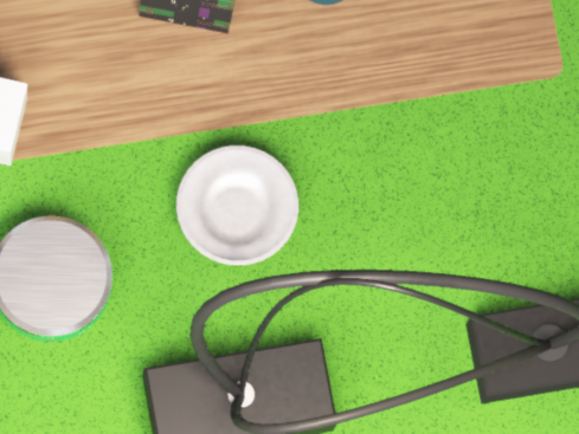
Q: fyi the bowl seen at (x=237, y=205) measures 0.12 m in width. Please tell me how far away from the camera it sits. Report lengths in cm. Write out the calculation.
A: Real size ≈ 12.0 cm (from the question)
Edge pixels: (177, 205), (297, 205)
Size in the image = 297 − 177 = 120 px
Focal length ≈ 4090 px
Distance = focal length × real size / size in the image = 4090 × 12.0 / 120 = 409.0 cm
